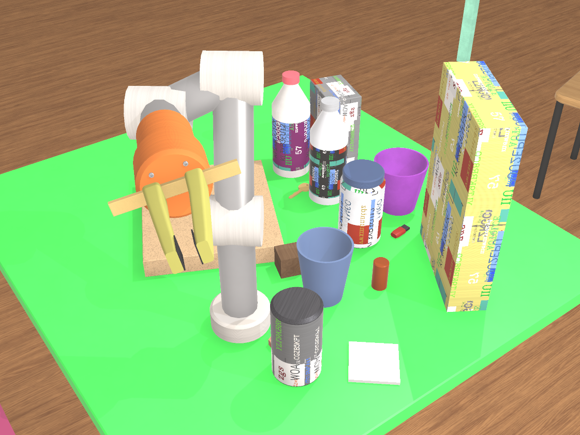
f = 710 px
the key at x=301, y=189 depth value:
127.5 centimeters
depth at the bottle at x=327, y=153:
117.7 centimeters
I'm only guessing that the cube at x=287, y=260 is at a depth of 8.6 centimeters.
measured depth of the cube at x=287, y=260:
106.9 centimeters
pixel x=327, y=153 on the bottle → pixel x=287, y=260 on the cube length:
21.2 centimeters
